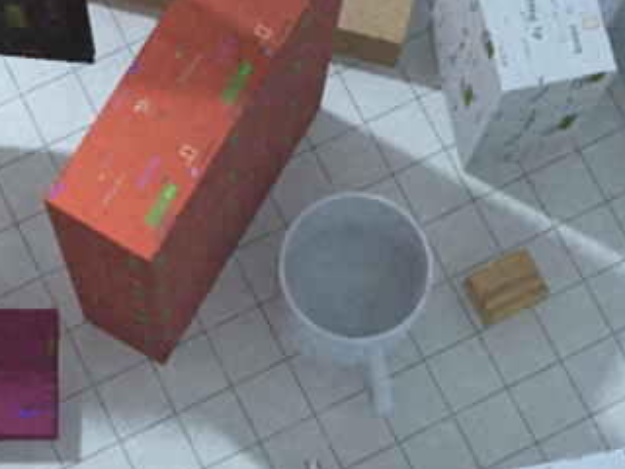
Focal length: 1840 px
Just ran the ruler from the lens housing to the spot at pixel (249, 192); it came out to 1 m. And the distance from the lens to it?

The camera sees the spot at pixel (249, 192) at a depth of 1 m.

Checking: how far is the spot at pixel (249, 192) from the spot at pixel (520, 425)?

The segment joining the spot at pixel (249, 192) and the spot at pixel (520, 425) has a length of 0.218 m.

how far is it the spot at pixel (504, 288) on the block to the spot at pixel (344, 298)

The direct distance between the spot at pixel (504, 288) on the block and the spot at pixel (344, 298) works out to 0.094 m.

